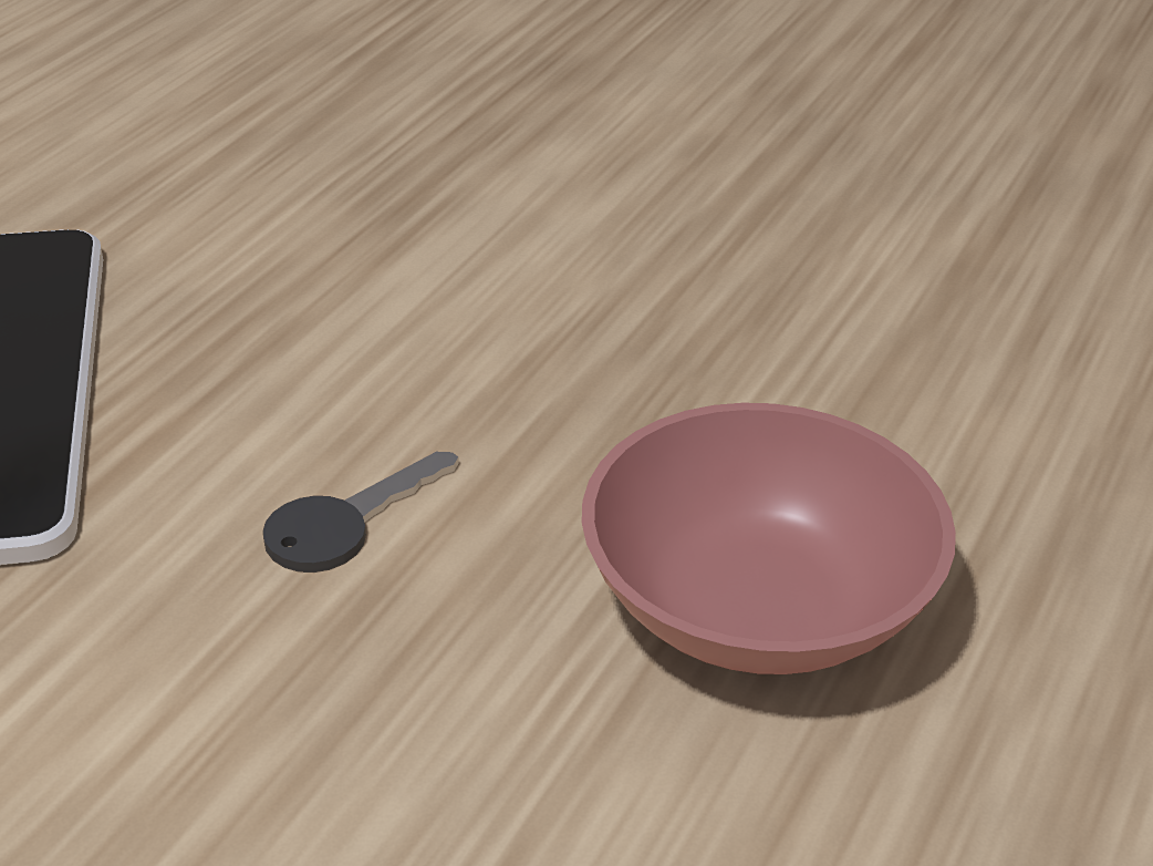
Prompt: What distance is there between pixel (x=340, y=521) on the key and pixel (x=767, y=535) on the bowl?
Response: The segment joining pixel (x=340, y=521) on the key and pixel (x=767, y=535) on the bowl has a length of 10.8 centimeters.

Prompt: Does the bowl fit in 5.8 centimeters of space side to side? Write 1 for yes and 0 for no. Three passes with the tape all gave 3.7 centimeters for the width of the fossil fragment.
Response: 0

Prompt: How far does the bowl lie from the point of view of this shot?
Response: Seen from the camera, the bowl lies at a depth of 43.4 centimeters.

